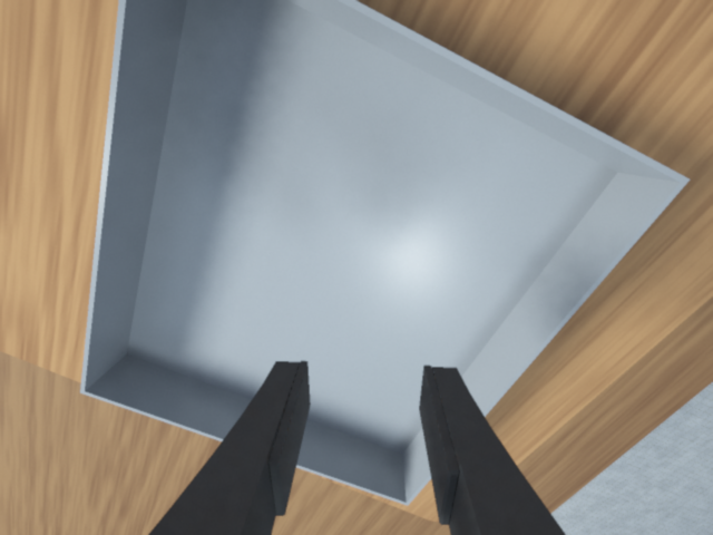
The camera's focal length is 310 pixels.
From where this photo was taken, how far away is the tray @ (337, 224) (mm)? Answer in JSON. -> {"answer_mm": 153}
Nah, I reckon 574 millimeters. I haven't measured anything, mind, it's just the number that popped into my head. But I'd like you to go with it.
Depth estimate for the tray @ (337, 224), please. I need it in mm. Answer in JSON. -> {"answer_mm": 153}
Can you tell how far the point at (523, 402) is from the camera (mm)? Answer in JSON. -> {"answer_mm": 194}
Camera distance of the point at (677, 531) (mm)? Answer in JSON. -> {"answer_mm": 1680}
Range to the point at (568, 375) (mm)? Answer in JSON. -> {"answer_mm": 184}
